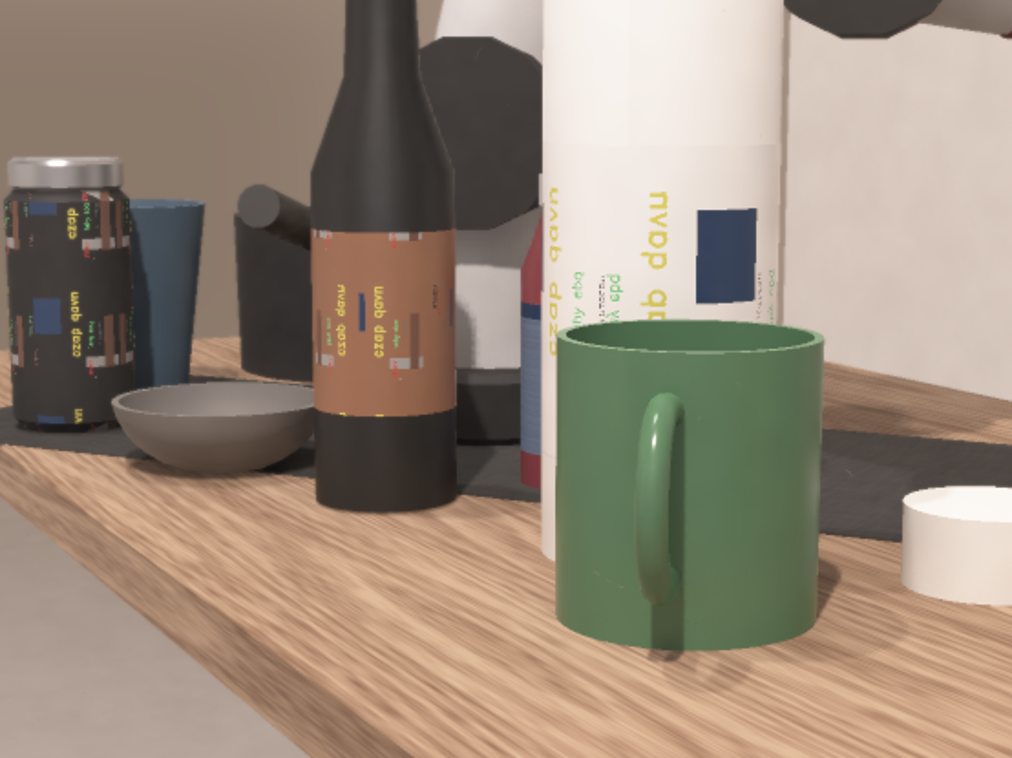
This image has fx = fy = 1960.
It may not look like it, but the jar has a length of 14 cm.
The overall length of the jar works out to 14 cm.
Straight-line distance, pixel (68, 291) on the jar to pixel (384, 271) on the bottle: 25 cm.
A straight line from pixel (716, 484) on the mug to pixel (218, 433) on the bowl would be 33 cm long.
